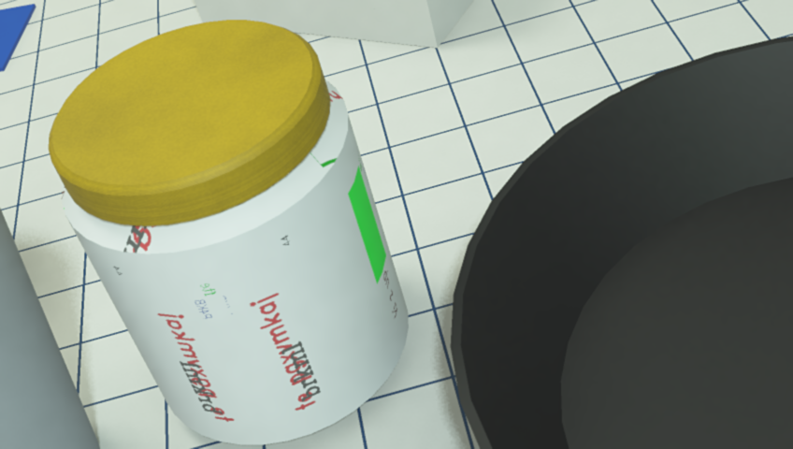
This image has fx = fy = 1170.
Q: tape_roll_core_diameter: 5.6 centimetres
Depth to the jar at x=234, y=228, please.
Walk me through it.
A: Real size ≈ 8.4 cm
Endpoints: (98, 275), (371, 192)
Apparent size = √((371 − 98)² + (275 − 192)²) = 285 px
Distance = focal length × real size ÷ apparent size = 1170 × 8.4 ÷ 285 = 34.5 cm
